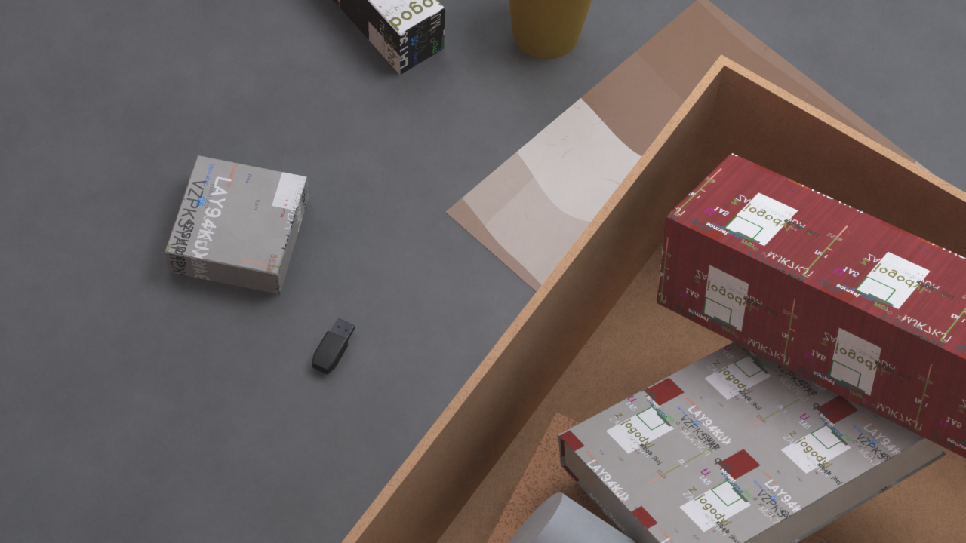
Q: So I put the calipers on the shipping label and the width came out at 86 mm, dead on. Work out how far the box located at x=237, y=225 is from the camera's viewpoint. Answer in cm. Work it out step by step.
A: Real span ≈ 7.8 cm
Endpoints: (178, 212), (297, 236)
Apparent span = sqrt((297 - 178)^2 + (236 - 212)^2) = 121 px
Focal length ≈ 1780 px
Distance = focal length * real span / apparent span = 1780 * 7.8 / 121 = 114.7 cm
